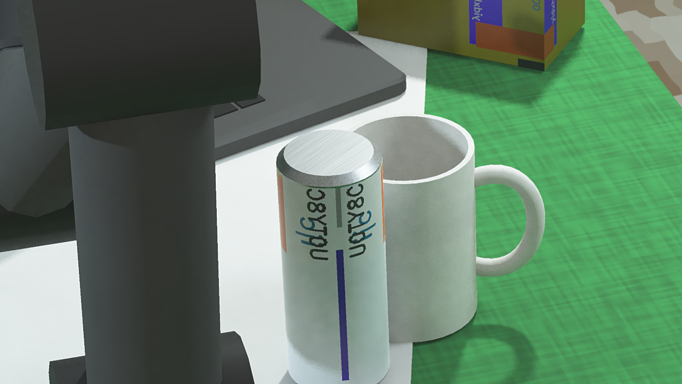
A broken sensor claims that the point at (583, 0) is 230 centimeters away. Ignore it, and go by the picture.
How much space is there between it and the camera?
184.5 centimeters

